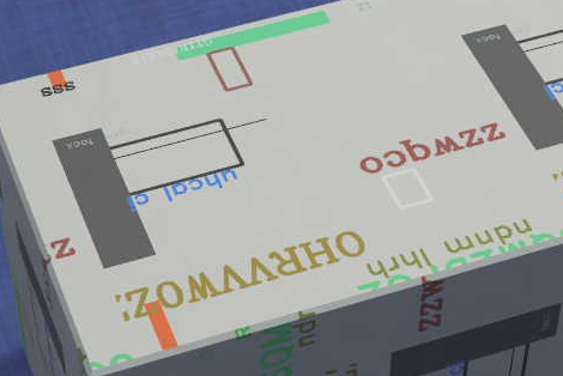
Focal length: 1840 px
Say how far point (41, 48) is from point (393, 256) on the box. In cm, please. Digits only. 16
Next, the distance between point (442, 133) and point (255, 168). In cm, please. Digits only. 3.2
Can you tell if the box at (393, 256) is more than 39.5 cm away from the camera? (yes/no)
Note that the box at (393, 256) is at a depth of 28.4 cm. no
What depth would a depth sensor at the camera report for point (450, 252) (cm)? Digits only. 28.5
